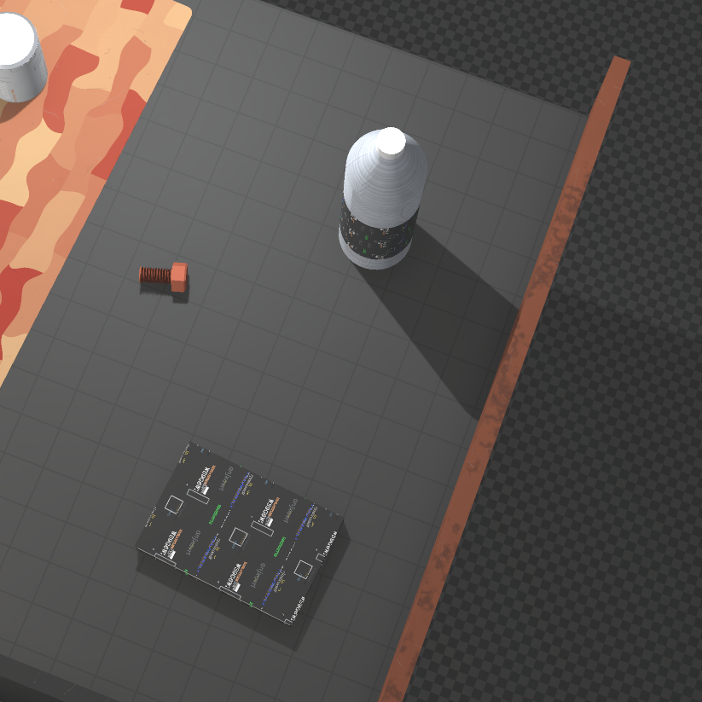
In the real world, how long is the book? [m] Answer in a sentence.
The longest visible dimension of the book is 0.2 m.
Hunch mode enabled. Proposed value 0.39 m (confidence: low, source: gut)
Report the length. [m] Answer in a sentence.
The true length of the book, not its pixel size, is 0.2 m.
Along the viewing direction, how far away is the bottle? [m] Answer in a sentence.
The camera is separated from the bottle by 2.02 m.
